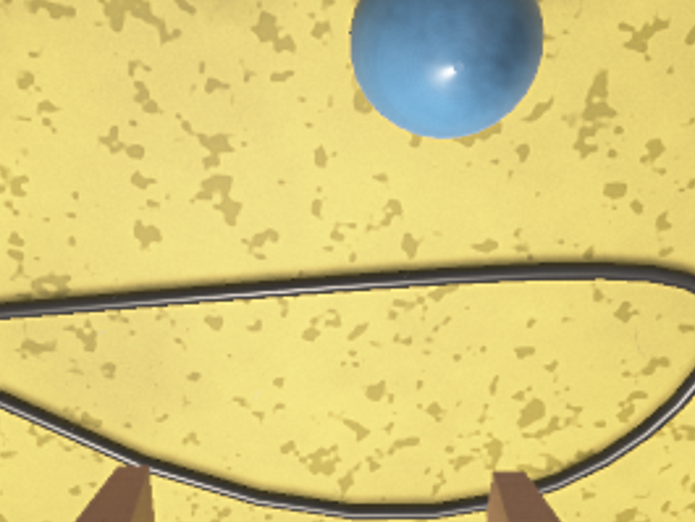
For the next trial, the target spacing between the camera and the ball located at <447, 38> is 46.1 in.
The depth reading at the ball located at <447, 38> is 7 in.
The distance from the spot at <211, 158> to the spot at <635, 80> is 4.3 in.
